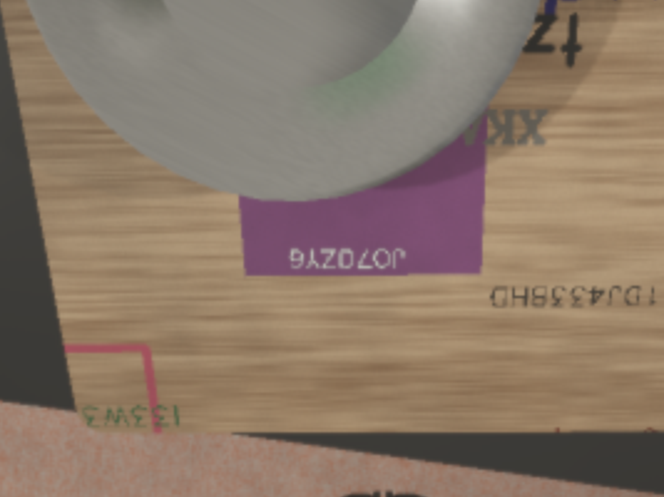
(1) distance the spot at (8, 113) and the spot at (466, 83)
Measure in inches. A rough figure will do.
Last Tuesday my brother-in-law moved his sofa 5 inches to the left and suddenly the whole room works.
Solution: 6
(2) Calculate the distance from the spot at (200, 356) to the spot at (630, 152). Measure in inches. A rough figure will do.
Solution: 7
